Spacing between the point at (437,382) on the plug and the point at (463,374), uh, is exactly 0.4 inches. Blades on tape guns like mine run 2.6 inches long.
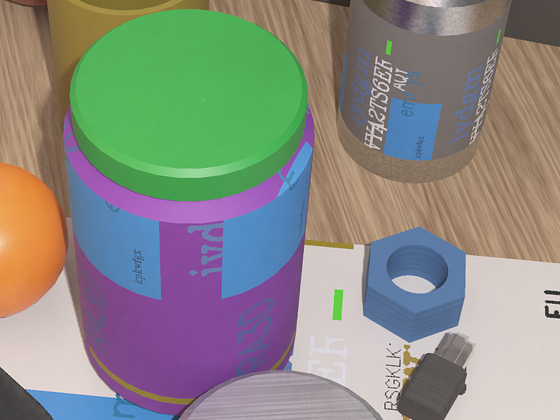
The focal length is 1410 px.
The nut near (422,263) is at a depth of 20.4 inches.
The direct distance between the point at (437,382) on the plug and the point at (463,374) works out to 0.4 inches.
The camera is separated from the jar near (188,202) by 15.6 inches.
